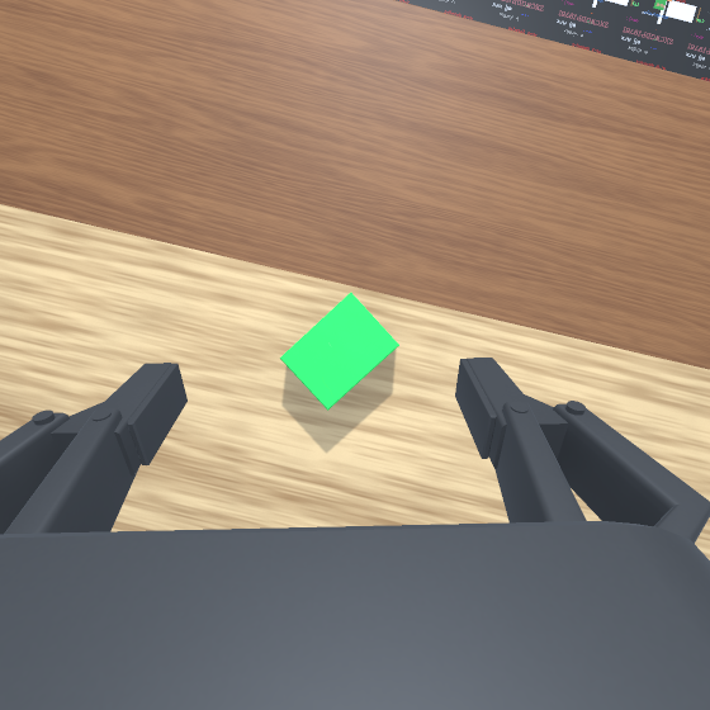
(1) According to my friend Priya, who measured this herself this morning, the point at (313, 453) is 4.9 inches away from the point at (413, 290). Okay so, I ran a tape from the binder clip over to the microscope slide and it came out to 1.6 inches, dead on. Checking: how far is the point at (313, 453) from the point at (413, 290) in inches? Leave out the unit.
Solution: 4.9
